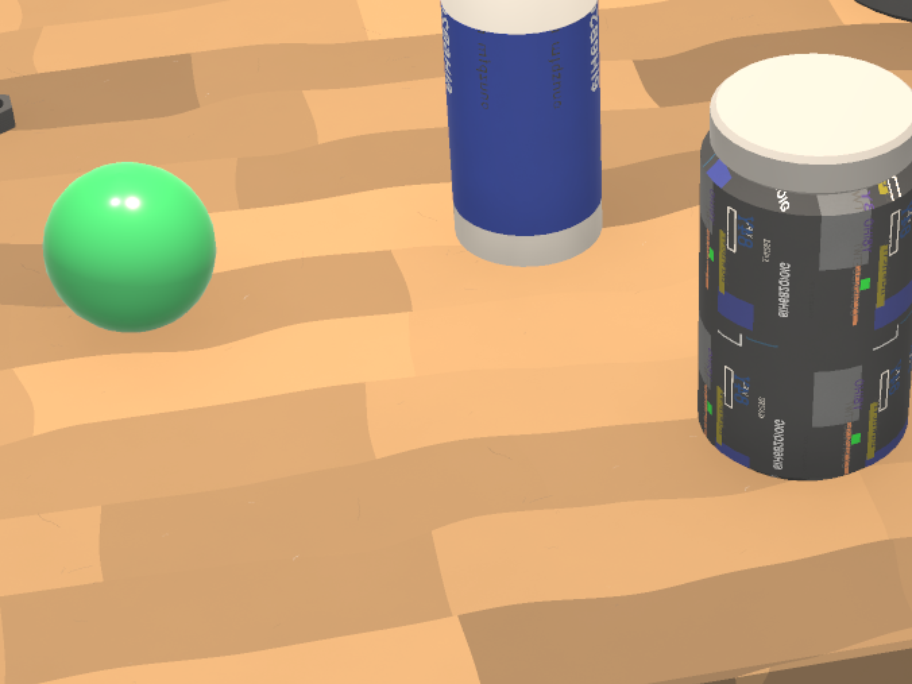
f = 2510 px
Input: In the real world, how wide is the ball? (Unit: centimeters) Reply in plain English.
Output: It's about 6.4 centimetres across.
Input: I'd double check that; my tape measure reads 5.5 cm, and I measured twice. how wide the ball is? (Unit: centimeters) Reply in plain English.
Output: No need to estimate: it's 5.5 centimetres.
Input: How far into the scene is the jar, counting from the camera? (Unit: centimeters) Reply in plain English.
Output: Depth: 72.3 centimetres.
